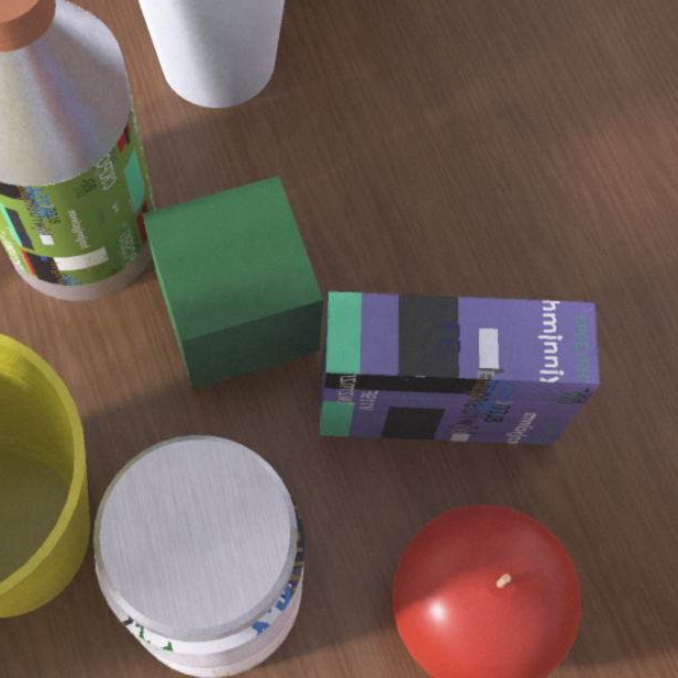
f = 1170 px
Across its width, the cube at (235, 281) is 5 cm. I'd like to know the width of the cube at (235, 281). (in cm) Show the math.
True span ≈ 5.0 cm (given)
So the width is 5.0 cm.
